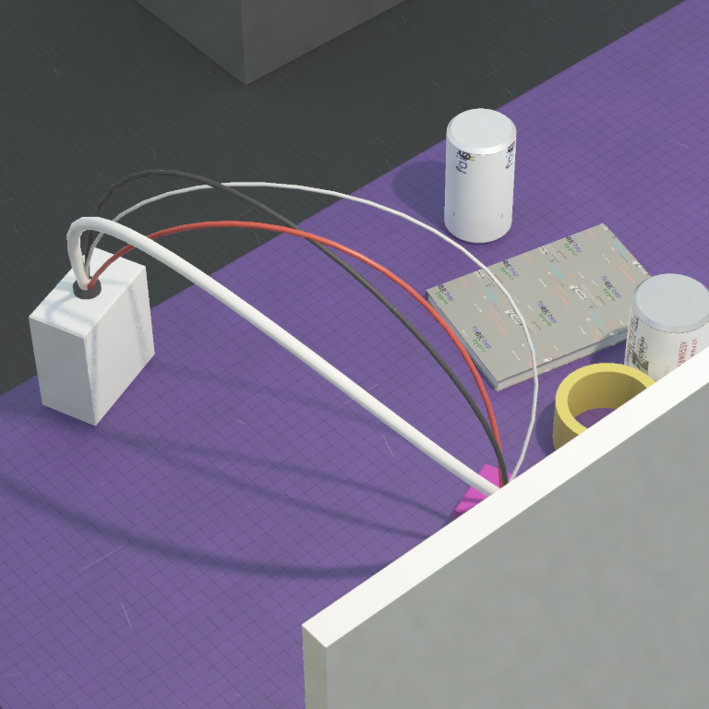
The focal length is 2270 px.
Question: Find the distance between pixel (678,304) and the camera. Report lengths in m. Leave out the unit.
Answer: 1.99

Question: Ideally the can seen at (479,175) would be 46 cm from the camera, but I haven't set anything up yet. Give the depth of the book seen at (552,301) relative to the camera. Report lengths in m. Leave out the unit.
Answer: 2.13

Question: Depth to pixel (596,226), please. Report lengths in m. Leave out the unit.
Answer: 2.2

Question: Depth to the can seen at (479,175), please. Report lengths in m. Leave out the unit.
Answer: 2.14

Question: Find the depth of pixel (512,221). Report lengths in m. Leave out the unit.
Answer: 2.23

